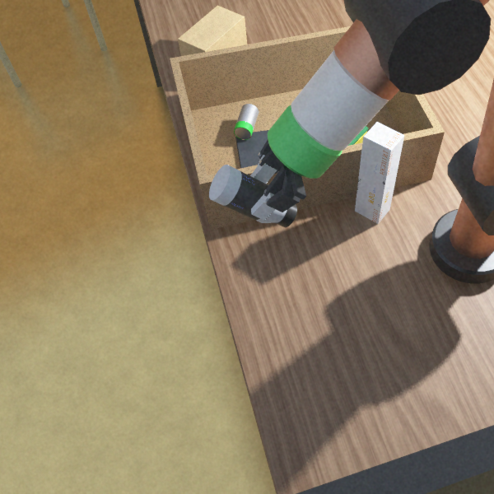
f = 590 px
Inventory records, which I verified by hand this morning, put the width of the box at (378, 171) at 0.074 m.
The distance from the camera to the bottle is 0.863 m.
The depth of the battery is 1.446 m.
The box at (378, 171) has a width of 0.074 m.
